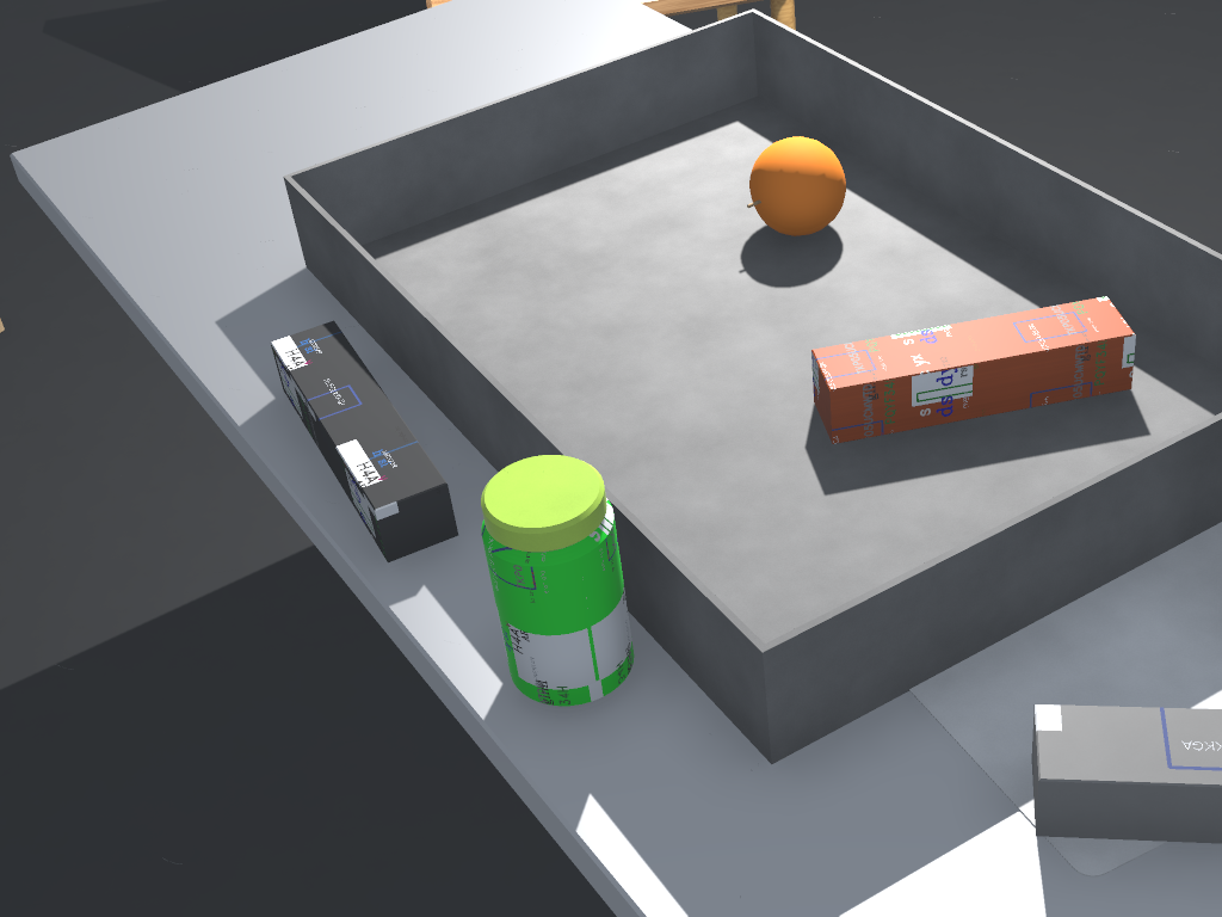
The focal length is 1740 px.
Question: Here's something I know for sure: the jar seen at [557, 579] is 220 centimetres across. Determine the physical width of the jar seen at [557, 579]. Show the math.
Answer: 220 centimetres can't be right, so I'll go by the picture.
Depth ≈ 85.2 cm
Edges: (493, 589), (621, 571)
Size in the image = √((621 − 493)² + (589 − 571)²) = 129 px
Actual size = depth × size in the image / focal length = 85.2 × 129 / 1740 = 6.3 cm
